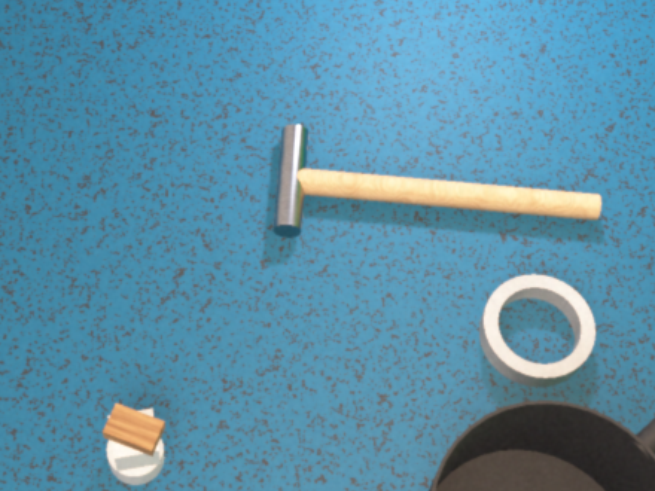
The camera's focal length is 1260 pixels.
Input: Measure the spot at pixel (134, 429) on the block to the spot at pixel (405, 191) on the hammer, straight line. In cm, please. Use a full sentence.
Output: The 3D distance between the spot at pixel (134, 429) on the block and the spot at pixel (405, 191) on the hammer comes to 35.7 cm.
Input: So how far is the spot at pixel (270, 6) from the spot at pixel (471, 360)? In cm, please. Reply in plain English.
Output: Straight-line distance, the spot at pixel (270, 6) to the spot at pixel (471, 360): 43.4 cm.
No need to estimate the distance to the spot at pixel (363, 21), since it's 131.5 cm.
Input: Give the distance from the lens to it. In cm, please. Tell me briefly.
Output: The depth of the spot at pixel (363, 21) is 131.5 cm.
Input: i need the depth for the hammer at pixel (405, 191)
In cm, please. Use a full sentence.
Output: The z-distance from the camera to the hammer at pixel (405, 191) is 119.9 cm.
